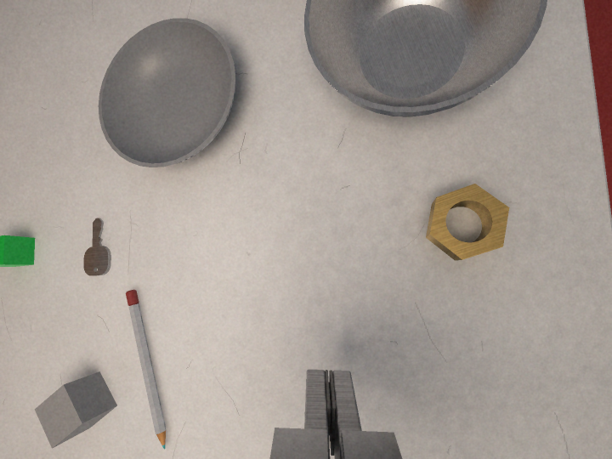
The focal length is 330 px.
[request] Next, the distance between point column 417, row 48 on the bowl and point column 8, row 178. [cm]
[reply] 36.6 cm
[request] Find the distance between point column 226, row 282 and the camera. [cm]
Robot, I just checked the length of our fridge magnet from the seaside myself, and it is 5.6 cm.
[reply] 23.7 cm
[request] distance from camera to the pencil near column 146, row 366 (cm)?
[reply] 23.7 cm
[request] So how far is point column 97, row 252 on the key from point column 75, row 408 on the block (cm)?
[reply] 11.2 cm
